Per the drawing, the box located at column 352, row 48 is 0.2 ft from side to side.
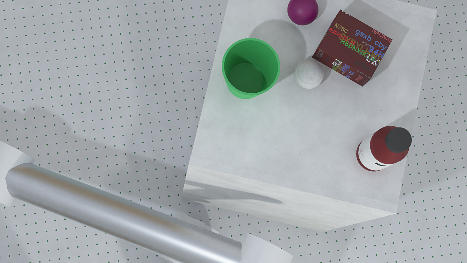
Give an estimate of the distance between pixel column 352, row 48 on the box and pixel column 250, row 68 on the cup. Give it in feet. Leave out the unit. 0.3
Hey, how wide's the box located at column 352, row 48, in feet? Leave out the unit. 0.2
